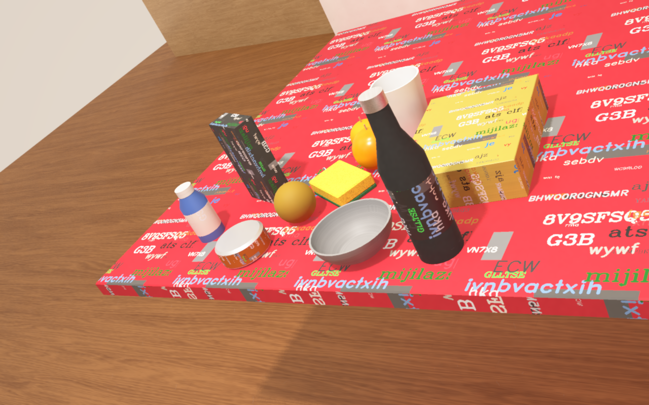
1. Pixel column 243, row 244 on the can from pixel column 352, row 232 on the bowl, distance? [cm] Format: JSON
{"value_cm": 17.4}
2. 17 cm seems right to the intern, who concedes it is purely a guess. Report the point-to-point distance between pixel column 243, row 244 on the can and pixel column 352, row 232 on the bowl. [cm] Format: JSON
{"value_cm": 17.4}
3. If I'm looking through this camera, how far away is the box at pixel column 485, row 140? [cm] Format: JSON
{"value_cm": 93.5}
